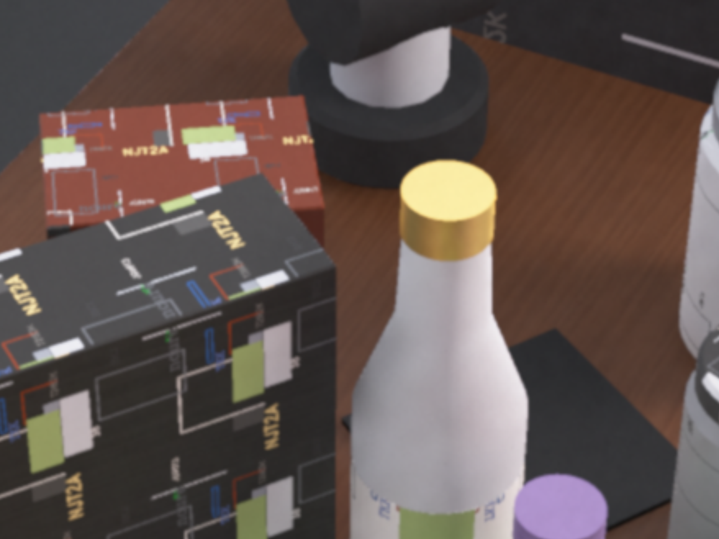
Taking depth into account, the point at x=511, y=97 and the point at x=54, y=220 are 39 centimeters apart.
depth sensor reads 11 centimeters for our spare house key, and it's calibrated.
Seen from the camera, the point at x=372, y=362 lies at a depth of 89 centimeters.
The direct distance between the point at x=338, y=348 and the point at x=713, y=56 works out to 34 centimeters.
